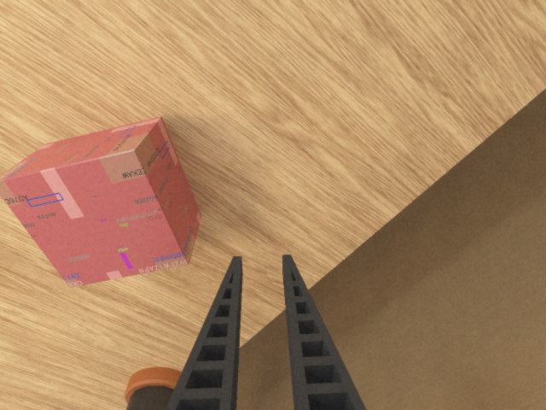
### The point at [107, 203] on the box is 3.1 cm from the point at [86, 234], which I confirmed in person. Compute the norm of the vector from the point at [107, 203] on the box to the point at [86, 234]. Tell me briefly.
It's 3.1 cm, as stated.

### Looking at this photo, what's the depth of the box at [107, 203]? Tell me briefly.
It's 21.6 cm away.

